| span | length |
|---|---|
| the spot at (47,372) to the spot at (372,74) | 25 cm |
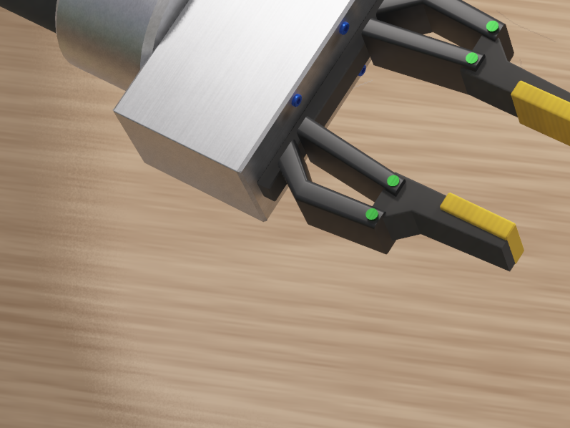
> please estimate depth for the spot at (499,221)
96.9 cm.
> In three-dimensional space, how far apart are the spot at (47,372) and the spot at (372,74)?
25 cm.
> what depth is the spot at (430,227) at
98.6 cm.
